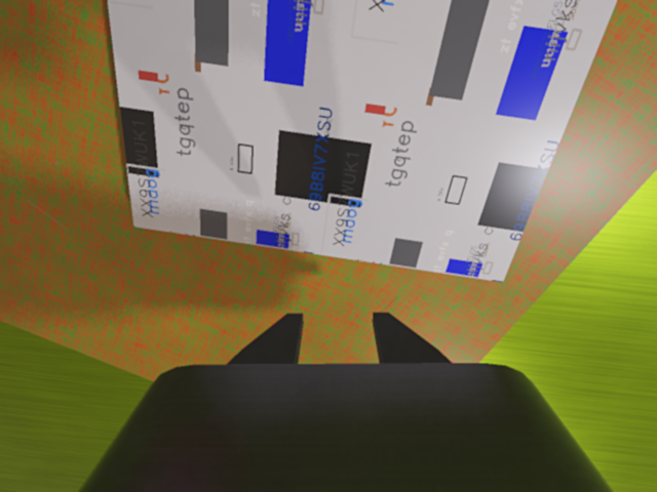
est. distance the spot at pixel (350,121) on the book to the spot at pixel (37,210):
174 millimetres
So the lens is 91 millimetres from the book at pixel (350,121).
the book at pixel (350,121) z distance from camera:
91 millimetres
